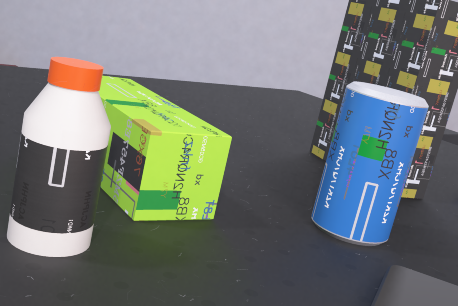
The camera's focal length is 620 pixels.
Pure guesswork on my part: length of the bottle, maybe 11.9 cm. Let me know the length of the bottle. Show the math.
Depth ≈ 35.9 cm
Endpoints: (47, 256), (76, 59)
Apparent span = √((76 − 47)² + (256 − 59)²) = 199 px
Physical span = depth × apparent span ÷ focal length = 35.9 × 199 ÷ 620 = 11.5 cm
